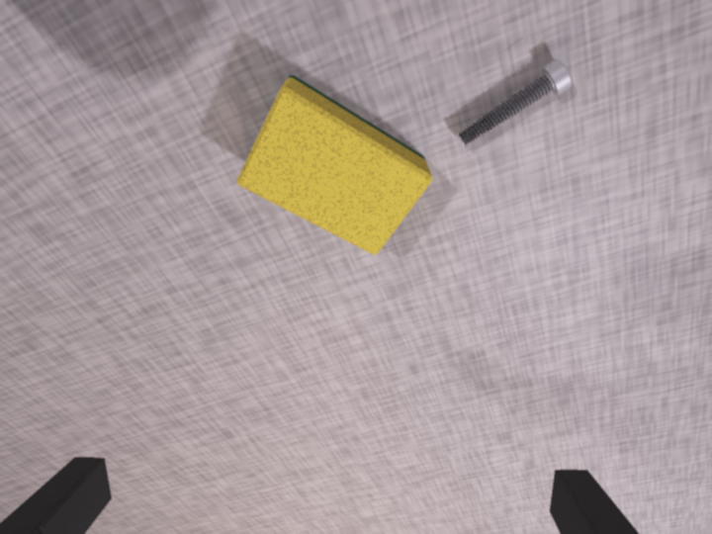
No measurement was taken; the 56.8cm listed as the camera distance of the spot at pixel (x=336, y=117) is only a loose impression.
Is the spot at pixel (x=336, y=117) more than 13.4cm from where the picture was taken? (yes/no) Yes.
